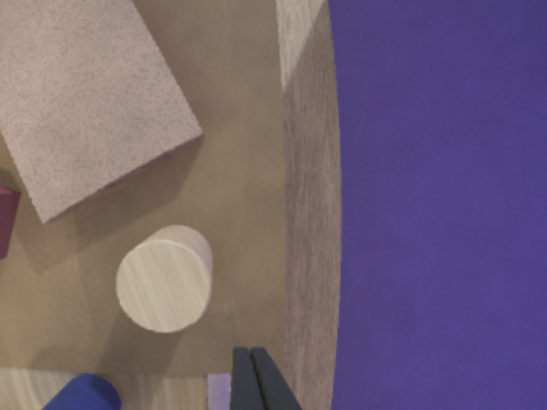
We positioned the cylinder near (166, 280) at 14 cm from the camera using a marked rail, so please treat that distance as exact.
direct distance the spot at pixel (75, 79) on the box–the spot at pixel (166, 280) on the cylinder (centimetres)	12
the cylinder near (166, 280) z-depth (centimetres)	14
